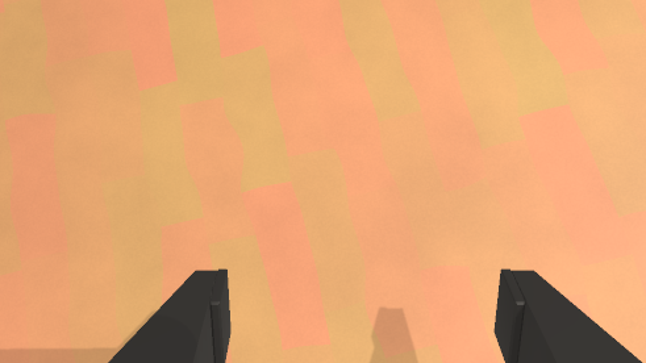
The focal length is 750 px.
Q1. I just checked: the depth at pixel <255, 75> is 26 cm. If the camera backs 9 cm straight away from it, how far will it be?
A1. 35 cm

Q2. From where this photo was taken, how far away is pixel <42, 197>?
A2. roughly 25.2 cm

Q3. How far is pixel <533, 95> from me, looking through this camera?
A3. roughly 24.7 cm

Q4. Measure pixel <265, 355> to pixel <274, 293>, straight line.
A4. roughly 1.9 cm

